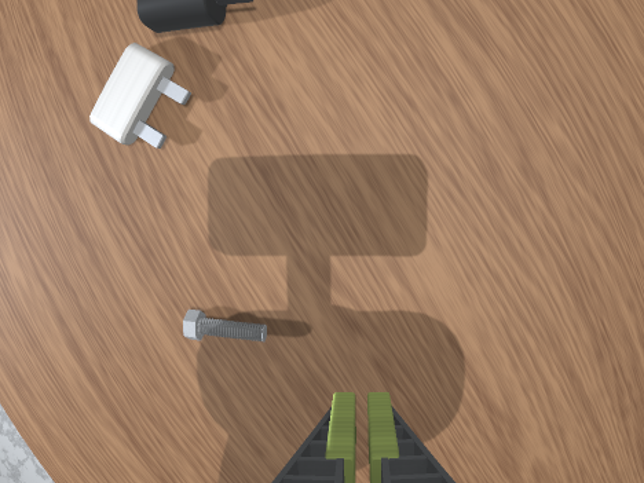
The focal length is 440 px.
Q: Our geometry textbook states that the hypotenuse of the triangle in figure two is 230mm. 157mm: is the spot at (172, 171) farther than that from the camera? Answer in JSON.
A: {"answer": true}
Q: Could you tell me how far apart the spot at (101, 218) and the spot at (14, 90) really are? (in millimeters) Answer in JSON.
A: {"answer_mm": 100}
